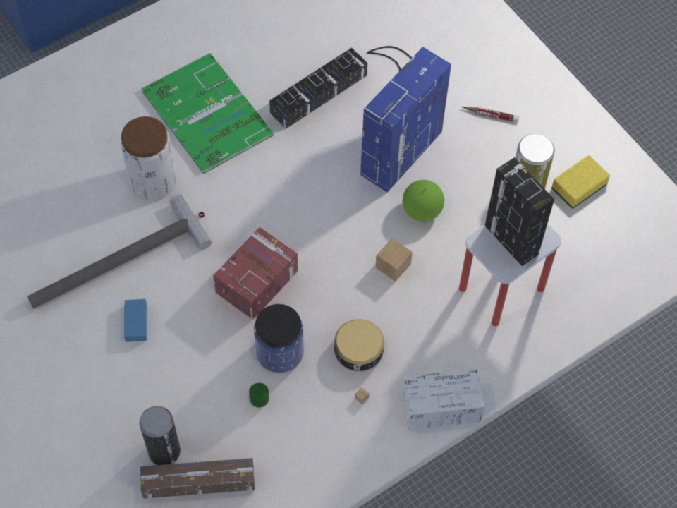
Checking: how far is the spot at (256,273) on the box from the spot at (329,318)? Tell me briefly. ~0.5 feet
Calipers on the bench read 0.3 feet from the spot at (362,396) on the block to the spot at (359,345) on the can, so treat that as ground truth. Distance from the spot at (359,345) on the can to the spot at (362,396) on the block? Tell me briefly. 0.3 feet, going by the figure you gave.
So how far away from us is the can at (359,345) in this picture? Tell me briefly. Depth: 7.8 feet.
